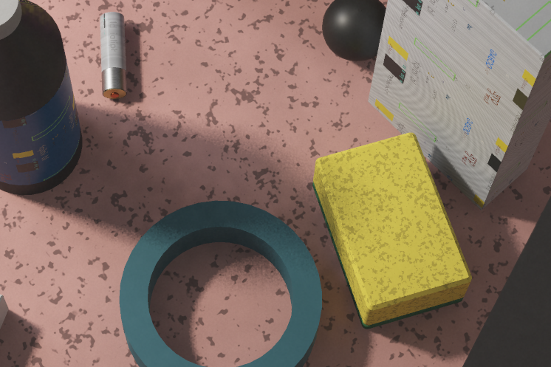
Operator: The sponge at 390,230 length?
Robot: about 9.3 cm
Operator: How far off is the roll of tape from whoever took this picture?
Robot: about 79.7 cm
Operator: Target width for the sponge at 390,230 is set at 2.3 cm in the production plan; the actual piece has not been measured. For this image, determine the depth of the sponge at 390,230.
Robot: about 77.8 cm
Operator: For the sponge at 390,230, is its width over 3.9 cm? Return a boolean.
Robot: true
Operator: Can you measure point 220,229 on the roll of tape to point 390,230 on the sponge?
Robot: about 9 cm
